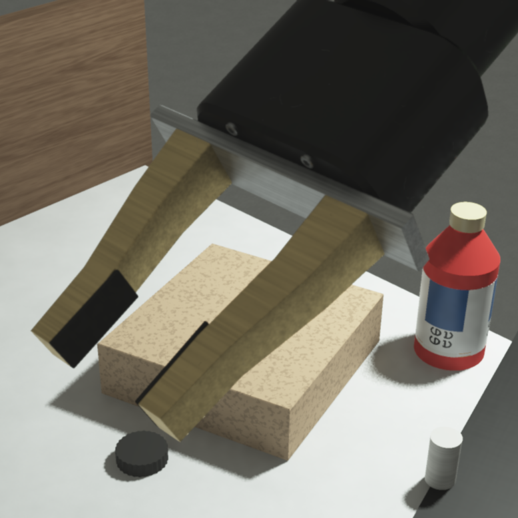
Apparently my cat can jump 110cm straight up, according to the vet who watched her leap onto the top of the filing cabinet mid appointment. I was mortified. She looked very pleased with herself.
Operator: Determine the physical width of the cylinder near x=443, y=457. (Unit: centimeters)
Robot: approximately 2.4cm
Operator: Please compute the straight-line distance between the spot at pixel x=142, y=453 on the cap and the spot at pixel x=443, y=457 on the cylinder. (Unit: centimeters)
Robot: approximately 23.4cm
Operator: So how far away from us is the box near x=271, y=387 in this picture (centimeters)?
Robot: approximately 84.5cm
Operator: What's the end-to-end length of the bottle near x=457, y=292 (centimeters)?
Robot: approximately 15.2cm
